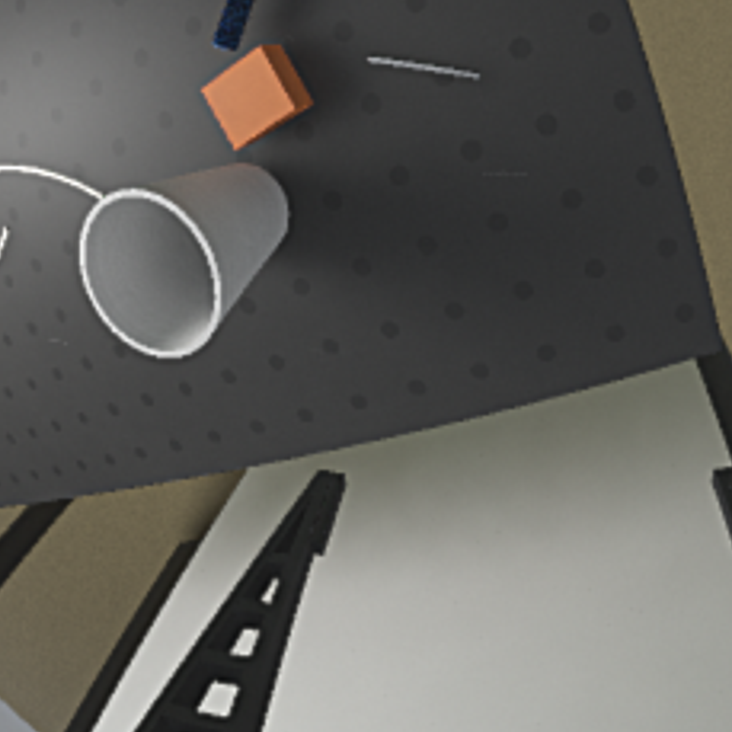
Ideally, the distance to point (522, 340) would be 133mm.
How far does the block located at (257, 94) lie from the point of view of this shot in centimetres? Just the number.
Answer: 30.7
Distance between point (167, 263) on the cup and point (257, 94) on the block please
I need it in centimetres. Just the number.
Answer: 10.5
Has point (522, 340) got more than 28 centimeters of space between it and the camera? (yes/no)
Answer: yes
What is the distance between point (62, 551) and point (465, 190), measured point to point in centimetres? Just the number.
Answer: 239.1
